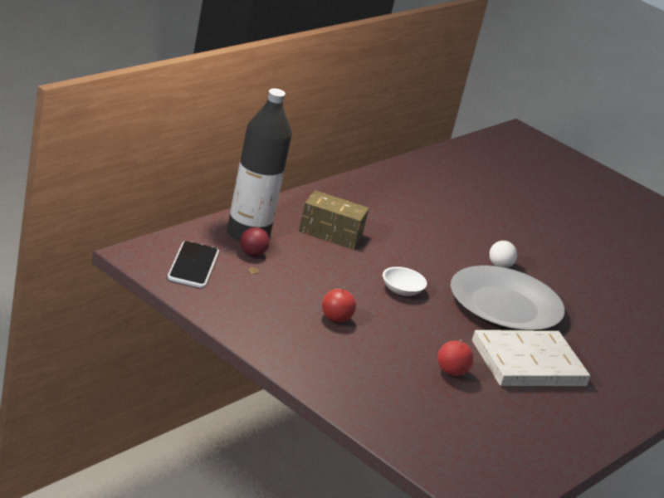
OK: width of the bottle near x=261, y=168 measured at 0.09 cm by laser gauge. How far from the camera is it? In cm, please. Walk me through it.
0.09 cm can't be right, so I'll go by the picture.
Physical size ≈ 8.7 cm
Endpoints: (240, 161), (284, 170)
Apparent size = √((284 - 240)² + (170 - 161)²) = 45 px
Focal length ≈ 1470 px
Depth = focal length × physical size / apparent size = 1470 × 8.7 / 45 = 284.2 cm
